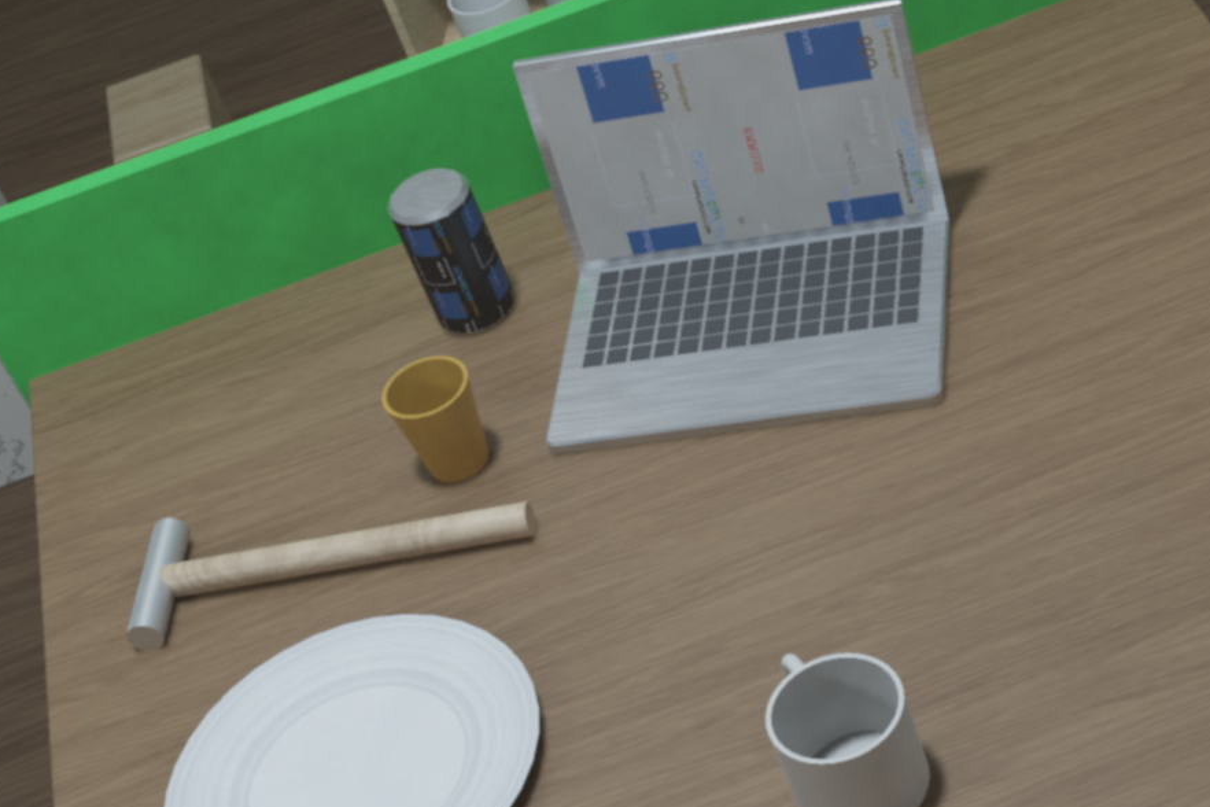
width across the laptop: 1 foot
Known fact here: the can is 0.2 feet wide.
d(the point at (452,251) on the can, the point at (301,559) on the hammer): 0.9 feet
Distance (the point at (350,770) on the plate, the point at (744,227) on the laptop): 1.7 feet
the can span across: 0.2 feet
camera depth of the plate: 5.3 feet
